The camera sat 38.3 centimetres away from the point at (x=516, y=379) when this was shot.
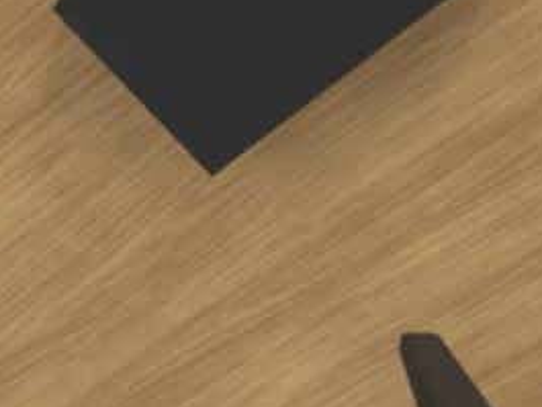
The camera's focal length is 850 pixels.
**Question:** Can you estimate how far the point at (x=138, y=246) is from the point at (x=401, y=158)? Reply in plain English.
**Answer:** Measured in 3D, the distance from the point at (x=401, y=158) to the point at (x=138, y=246) is 10.8 centimetres.

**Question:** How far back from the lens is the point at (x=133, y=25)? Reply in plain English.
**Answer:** The z-distance from the camera to the point at (x=133, y=25) is 25.8 centimetres.

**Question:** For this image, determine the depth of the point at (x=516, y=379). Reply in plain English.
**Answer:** Relative to the camera, the point at (x=516, y=379) sits at a depth of 38.3 centimetres.

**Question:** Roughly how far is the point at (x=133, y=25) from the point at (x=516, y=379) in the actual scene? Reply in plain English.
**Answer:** Taking depth into account, the point at (x=133, y=25) and the point at (x=516, y=379) are 23.2 centimetres apart.

